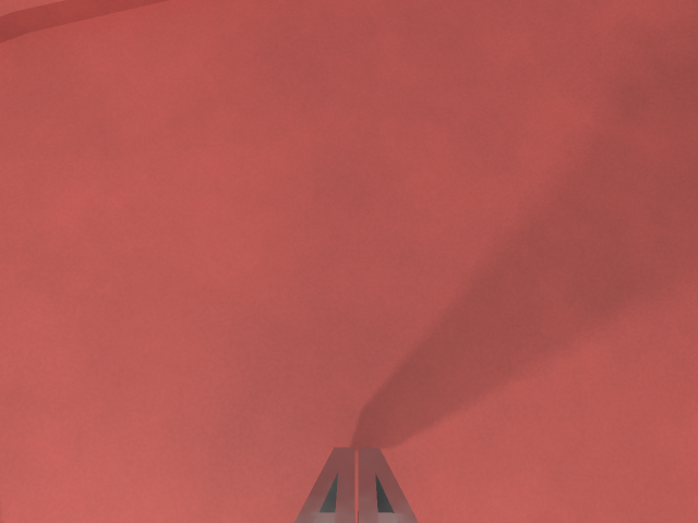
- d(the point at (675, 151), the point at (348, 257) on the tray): 0.1 metres.
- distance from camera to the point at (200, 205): 0.15 metres.
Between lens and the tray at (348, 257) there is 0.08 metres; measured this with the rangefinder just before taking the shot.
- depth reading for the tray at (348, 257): 0.08 metres.
